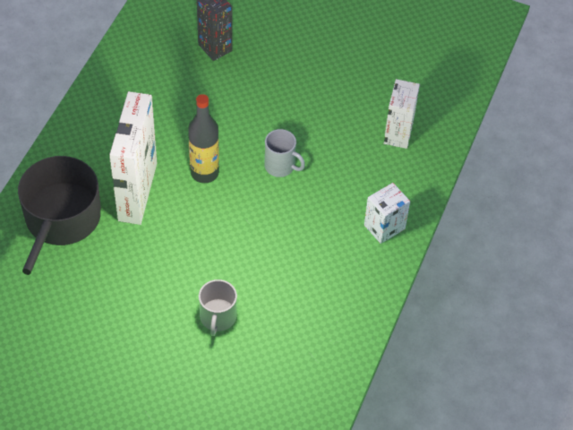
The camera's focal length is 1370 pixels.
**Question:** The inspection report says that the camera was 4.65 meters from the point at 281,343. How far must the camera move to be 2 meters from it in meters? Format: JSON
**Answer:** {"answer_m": 2.65}

